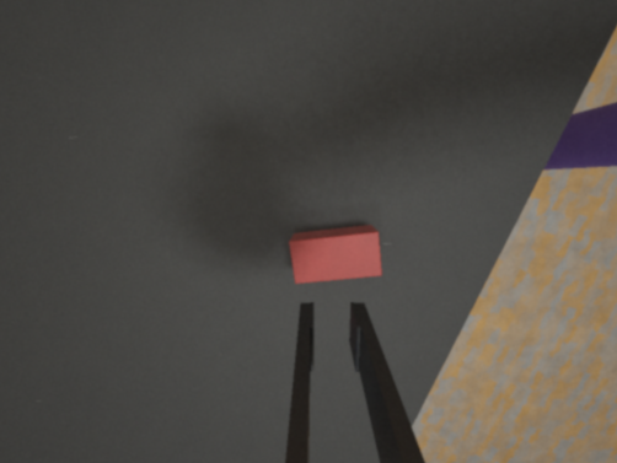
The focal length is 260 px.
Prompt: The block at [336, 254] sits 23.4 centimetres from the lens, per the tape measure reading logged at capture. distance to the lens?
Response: 23.4 centimetres

